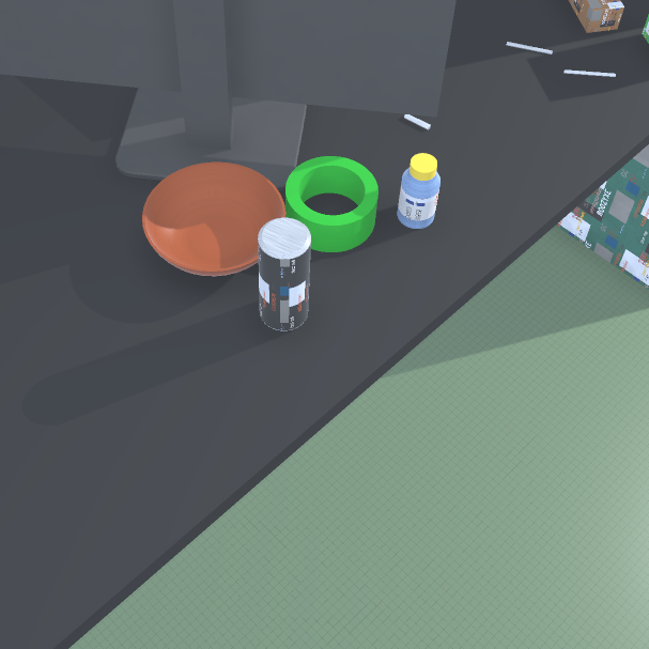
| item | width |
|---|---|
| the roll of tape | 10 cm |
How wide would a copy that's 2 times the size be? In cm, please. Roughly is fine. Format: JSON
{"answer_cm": 20}
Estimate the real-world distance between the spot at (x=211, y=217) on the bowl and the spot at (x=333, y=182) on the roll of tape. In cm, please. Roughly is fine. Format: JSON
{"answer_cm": 15}
